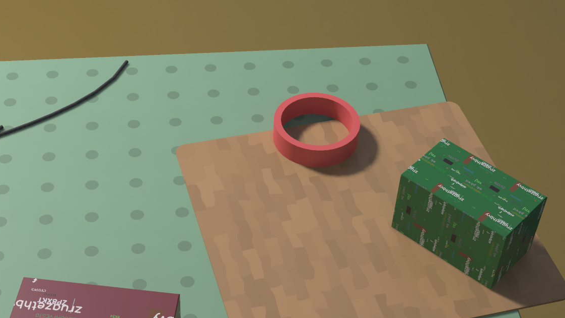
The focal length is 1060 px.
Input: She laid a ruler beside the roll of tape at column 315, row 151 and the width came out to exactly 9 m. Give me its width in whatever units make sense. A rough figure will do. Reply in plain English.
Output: I think there's been a mix-up: it looks like 9 cm, not 9 m.
